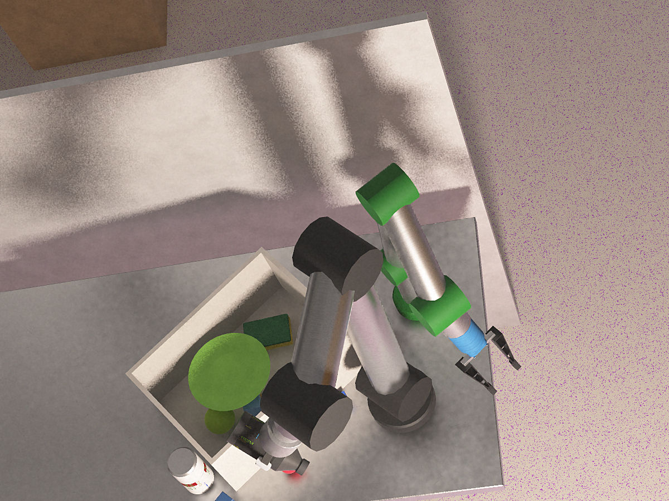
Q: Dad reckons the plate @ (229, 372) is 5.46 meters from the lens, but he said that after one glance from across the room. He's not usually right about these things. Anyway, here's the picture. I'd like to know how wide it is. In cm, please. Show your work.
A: Distance from the camera ≈ 305.4 cm
Edge pixels: (188, 371), (269, 371)
Size in pixels = 269 - 188 = 81 px
Focal length ≈ 1420 px
True size = distance from the camera * size in pixels / focal length = 305.4 * 81 / 1420 = 17.4 cm
